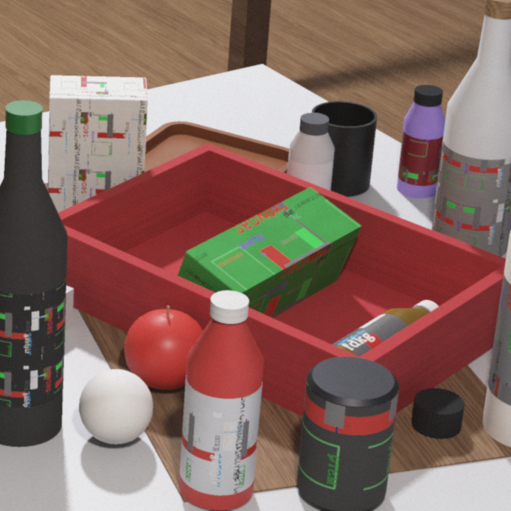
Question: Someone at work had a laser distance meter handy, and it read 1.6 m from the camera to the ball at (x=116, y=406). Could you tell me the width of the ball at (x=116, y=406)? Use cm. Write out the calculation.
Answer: Depth = 160.0 cm (given)
Opposite edges: (79, 406), (152, 406)
Size in pixels = 152 - 79 = 73 px
Focal length: about 1920 px
True size = depth * size in pixels / focal length = 160.0 * 73 / 1920 = 6.1 cm
